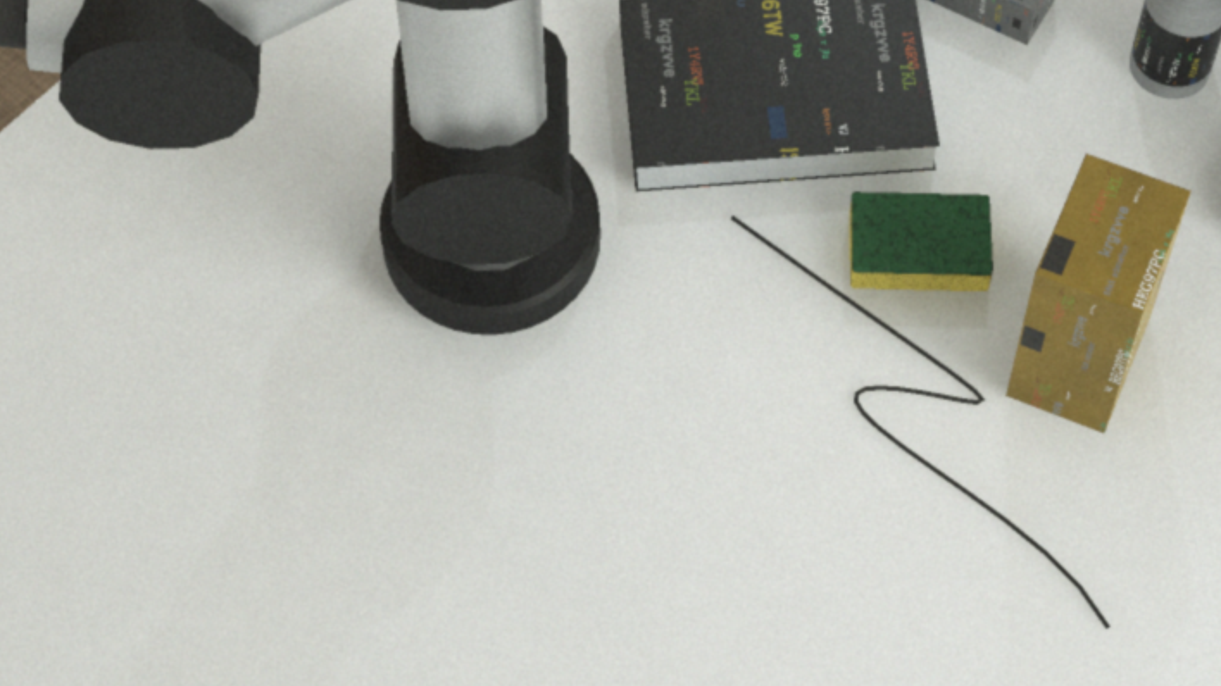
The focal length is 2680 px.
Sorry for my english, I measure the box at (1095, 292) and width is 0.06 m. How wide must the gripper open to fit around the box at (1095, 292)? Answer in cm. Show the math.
Actual span ≈ 6.0 cm, as given
No estimate is needed, so the answer is 6.0 cm.
